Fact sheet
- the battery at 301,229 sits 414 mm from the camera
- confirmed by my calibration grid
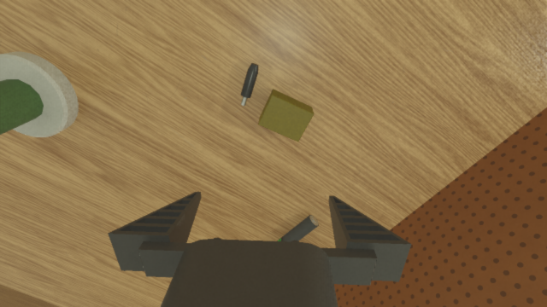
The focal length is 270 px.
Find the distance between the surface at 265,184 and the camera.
About 399 mm.
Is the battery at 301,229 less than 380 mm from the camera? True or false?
False.
